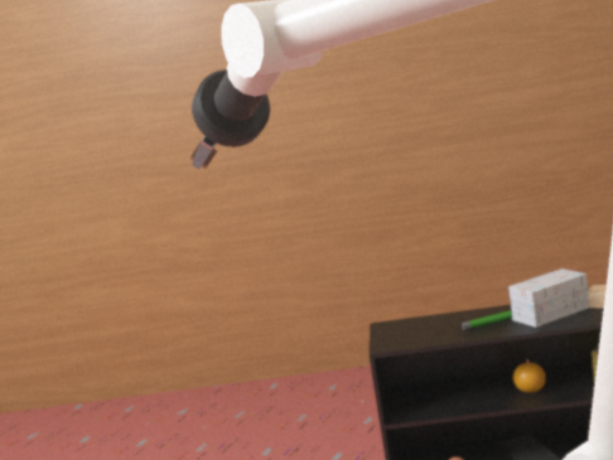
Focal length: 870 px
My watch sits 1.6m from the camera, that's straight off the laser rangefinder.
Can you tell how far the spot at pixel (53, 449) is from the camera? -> 3.38m
